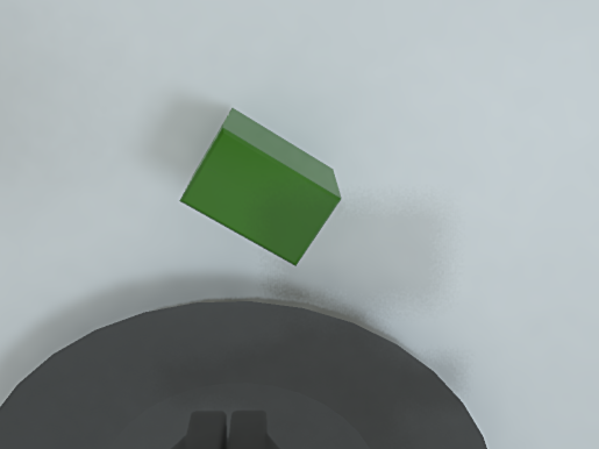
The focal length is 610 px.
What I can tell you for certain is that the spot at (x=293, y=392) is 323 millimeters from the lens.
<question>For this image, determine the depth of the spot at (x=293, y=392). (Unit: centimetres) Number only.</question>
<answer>32.3</answer>
